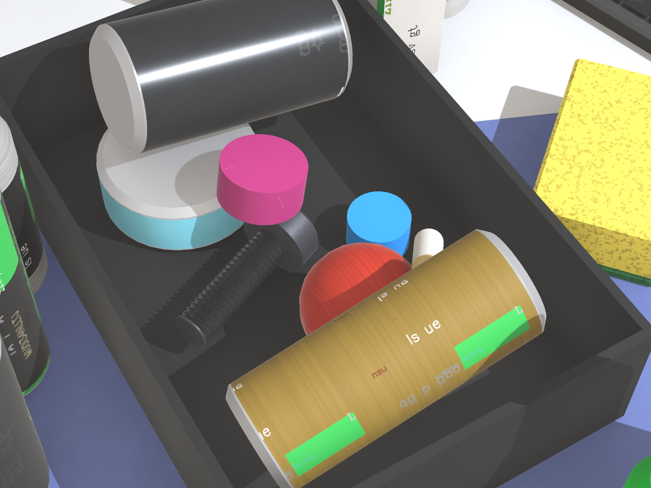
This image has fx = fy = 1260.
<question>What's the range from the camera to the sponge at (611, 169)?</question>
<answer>Approximately 65.2cm.</answer>
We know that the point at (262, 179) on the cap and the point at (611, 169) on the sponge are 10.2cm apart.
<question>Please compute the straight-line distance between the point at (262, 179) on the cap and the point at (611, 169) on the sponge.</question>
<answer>10.2cm.</answer>
